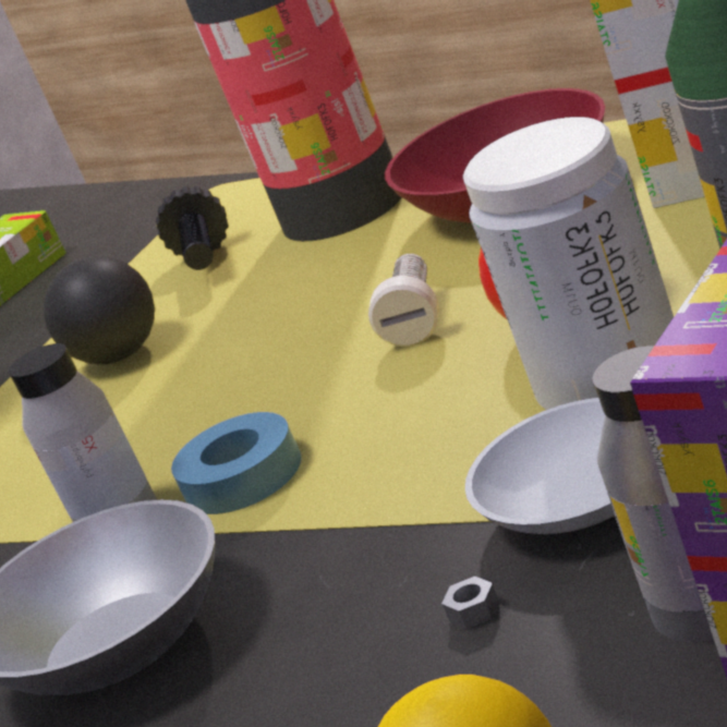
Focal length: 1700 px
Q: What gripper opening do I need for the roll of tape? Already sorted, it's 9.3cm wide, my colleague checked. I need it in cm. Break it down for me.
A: Actual span ≈ 9.3 cm, as given
There's nothing to calculate: the width is 9.3 cm.
